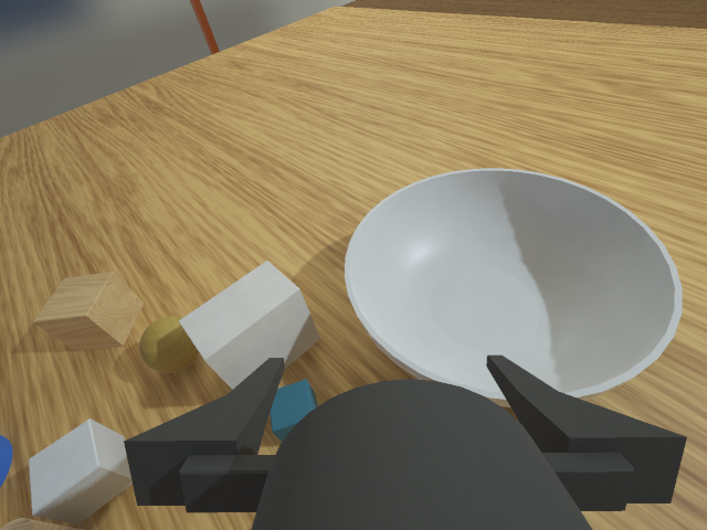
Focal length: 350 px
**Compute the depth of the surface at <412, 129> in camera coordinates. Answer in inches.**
~17.8 inches

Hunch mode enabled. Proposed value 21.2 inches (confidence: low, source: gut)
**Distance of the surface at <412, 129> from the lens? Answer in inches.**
~17.8 inches

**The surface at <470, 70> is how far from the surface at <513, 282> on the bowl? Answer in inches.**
~17.1 inches

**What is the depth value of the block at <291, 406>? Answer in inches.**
~8 inches

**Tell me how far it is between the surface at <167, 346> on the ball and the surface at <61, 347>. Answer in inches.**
~5.3 inches

